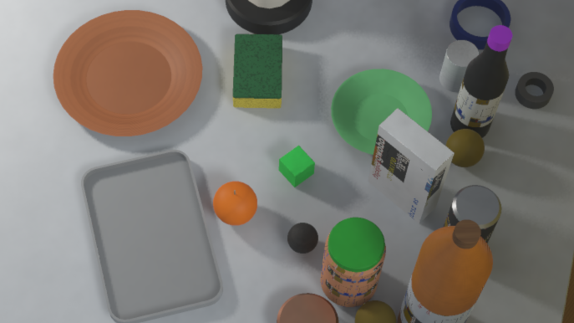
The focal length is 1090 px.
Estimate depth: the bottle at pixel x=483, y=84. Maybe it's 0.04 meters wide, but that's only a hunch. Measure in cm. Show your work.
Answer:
Actual size ≈ 5.9 cm
Edge pixels: (464, 74), (505, 87)
Size in the image = √((505 - 464)² + (87 - 74)²) = 43 px
Depth = focal length · actual size / size in the image = 1090 · 5.9 / 43 = 149.6 cm
